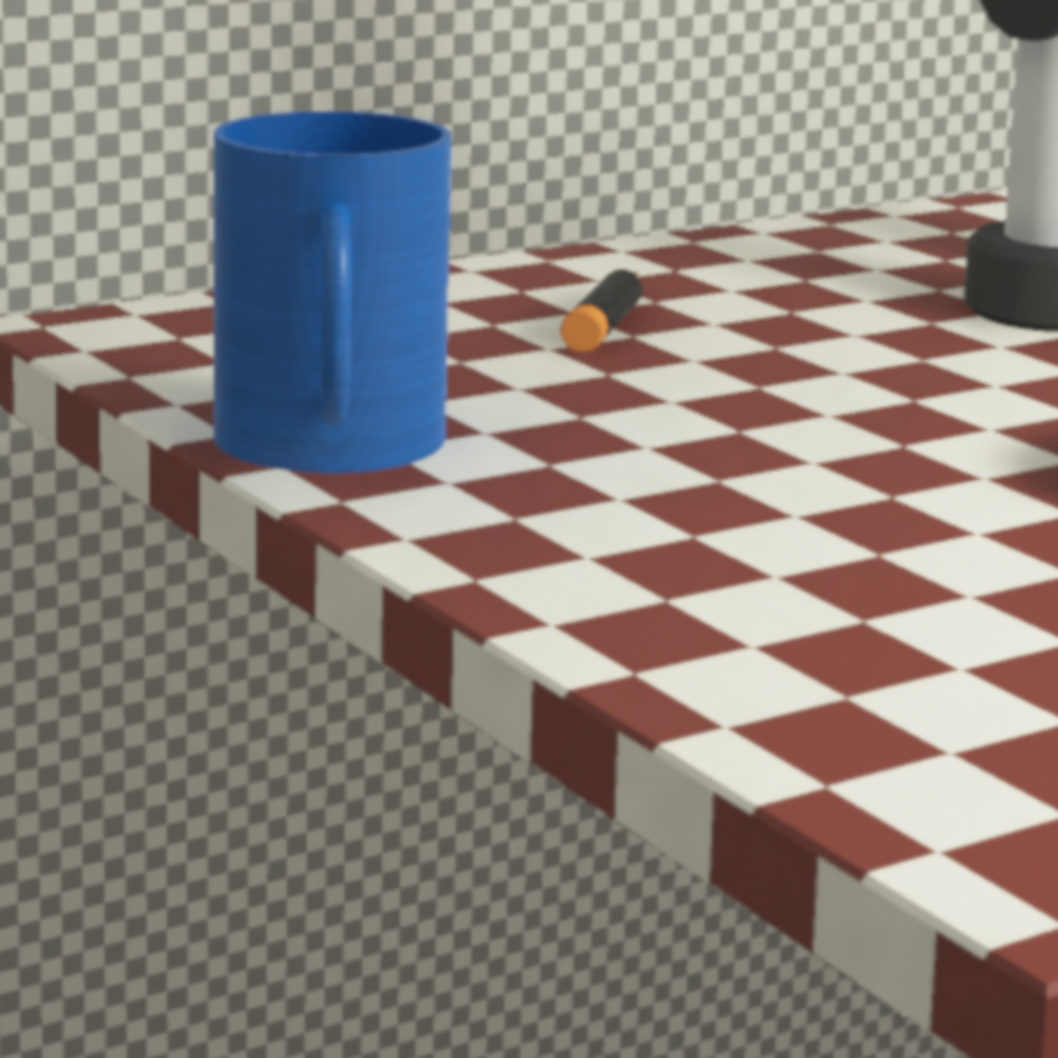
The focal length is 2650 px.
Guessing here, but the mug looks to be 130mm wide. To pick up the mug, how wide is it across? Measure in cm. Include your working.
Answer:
Depth ≈ 93.6 cm
Edges: (214, 292), (447, 292)
Size in the image = 447 − 214 = 233 px
Physical size = depth × size in the image / focal length = 93.6 × 233 / 2650 = 8.2 cm
